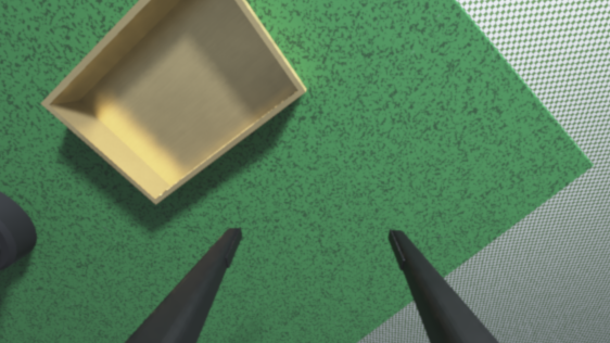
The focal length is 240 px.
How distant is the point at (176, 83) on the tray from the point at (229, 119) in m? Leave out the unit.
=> 0.044
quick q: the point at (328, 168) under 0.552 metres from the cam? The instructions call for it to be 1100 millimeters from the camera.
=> Yes.
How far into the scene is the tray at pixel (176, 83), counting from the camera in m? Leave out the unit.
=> 0.175
